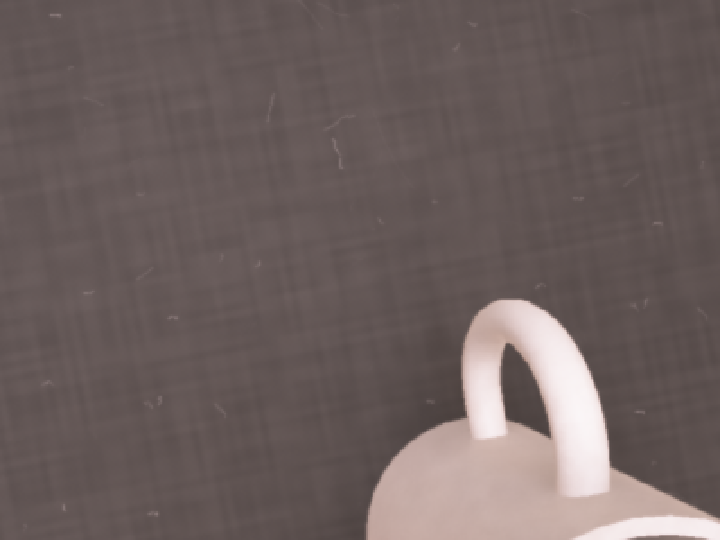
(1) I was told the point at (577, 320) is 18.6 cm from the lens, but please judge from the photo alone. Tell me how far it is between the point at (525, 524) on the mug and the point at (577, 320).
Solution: Roughly 11.3 cm.
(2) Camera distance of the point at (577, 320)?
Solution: Roughly 24.7 cm.
